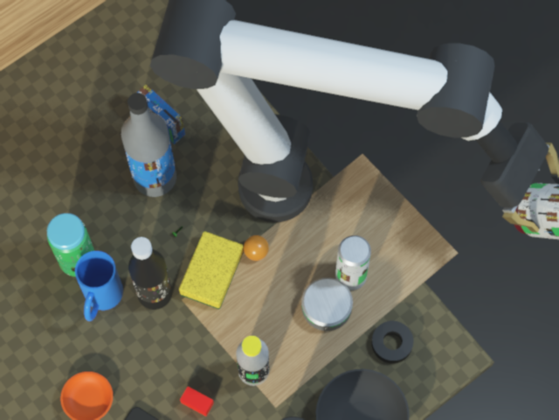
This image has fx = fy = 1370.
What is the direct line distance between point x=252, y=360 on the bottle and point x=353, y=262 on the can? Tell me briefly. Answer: Straight line: 0.7 feet.
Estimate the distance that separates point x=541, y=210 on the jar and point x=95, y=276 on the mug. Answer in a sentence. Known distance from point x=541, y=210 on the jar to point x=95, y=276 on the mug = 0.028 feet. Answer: Roughly 2.5 feet. The 0.028 feet figure must have the wrong number or unit.
